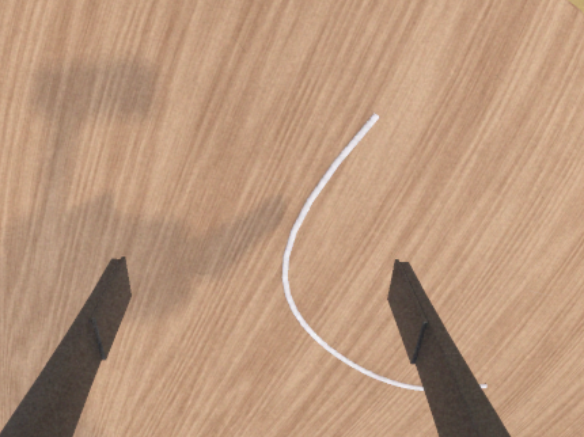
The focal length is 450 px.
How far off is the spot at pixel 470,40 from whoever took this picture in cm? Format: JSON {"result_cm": 20.3}
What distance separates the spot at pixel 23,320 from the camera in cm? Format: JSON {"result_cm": 29.1}
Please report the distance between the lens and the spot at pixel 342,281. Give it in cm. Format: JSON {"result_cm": 26.7}
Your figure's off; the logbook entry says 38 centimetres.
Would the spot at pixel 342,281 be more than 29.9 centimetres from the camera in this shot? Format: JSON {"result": true}
